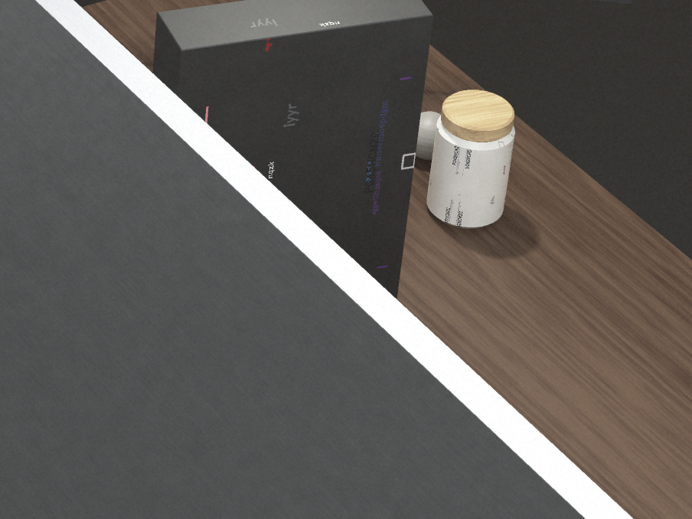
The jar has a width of 0.07 m.
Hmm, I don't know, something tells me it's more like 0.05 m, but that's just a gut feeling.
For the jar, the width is 0.07 m.
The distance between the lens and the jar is 2.63 m.
